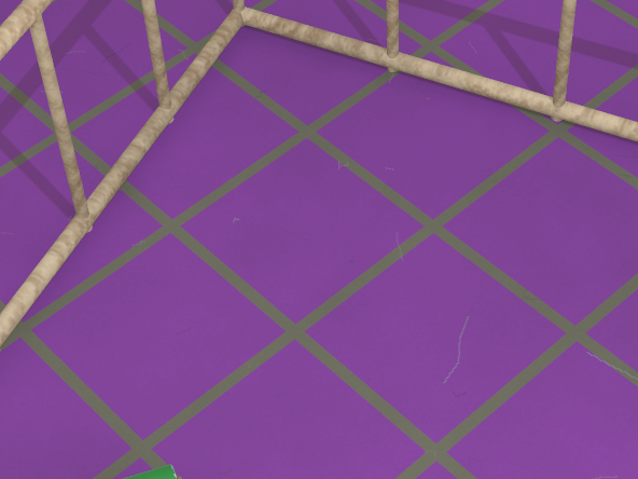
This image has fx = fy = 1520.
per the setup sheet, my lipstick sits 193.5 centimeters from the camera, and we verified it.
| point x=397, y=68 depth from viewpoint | 45.3 centimeters |
